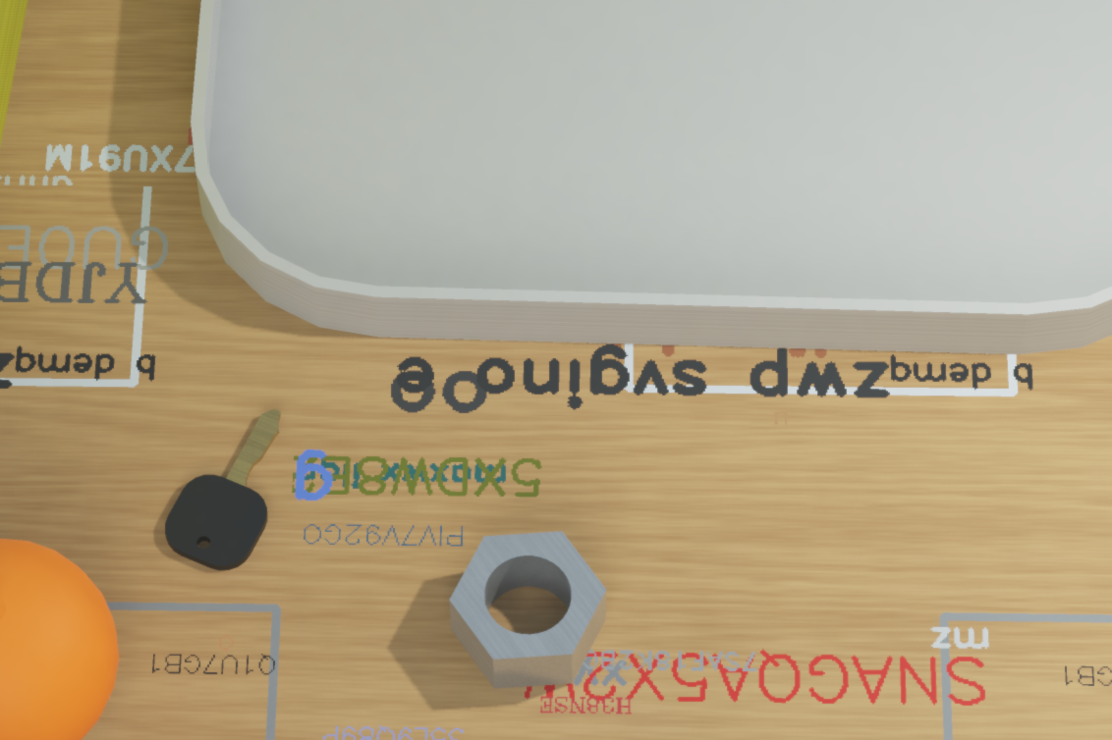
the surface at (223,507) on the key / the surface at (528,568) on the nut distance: 9.2 cm.
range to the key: 118.4 cm.
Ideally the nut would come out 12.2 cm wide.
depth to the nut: 116.2 cm.
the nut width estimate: 4.4 cm.
